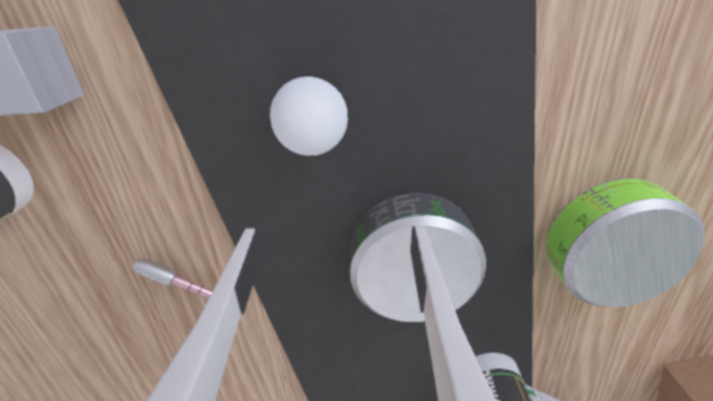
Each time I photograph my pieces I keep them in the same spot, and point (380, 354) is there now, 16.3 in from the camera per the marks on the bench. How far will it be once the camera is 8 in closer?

8.3 in

